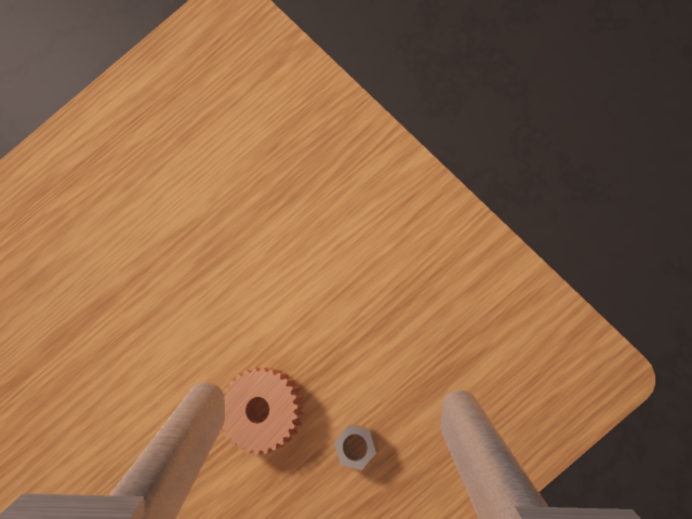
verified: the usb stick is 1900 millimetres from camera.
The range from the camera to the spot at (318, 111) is 251 millimetres.
